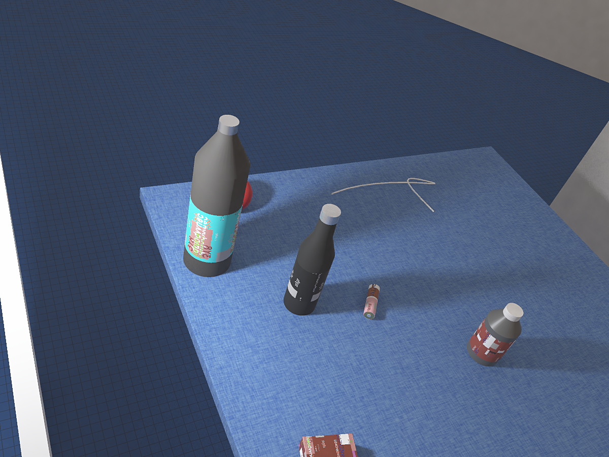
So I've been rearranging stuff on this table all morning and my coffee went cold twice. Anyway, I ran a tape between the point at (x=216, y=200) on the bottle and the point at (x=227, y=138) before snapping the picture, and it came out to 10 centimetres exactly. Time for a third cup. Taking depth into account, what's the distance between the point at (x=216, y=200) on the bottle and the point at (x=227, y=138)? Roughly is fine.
10 centimetres
